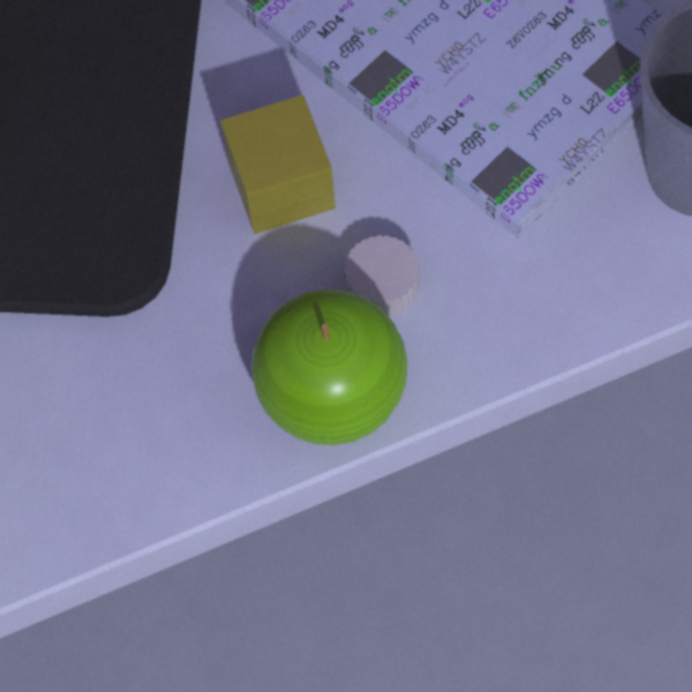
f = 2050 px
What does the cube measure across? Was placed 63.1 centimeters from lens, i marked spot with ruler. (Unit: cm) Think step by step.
Depth ≈ 63.1 cm (your figure)
Edge pixels: (234, 178), (324, 149)
Span in pixels = √((324 − 234)² + (178 − 149)²) = 95 px
Actual span = depth × span in pixels / focal length = 63.1 × 95 / 2050 = 2.9 cm
